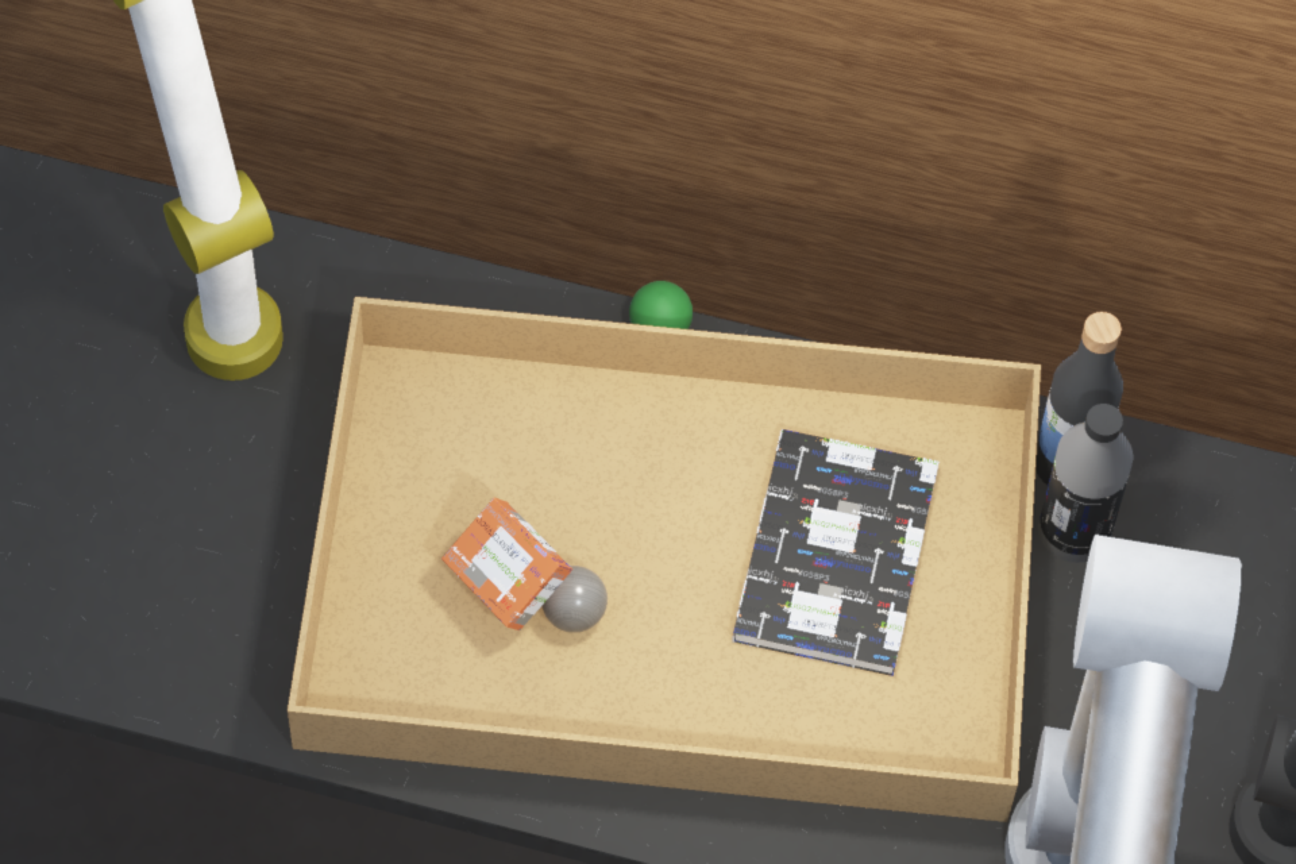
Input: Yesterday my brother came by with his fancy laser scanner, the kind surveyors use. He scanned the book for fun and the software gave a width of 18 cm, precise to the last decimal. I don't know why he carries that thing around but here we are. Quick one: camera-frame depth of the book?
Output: 413 cm.
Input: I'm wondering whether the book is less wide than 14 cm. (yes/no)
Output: No.
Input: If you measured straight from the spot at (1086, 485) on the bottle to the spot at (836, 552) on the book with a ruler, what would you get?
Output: 30 cm.
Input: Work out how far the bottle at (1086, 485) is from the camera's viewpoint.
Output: 401 cm.
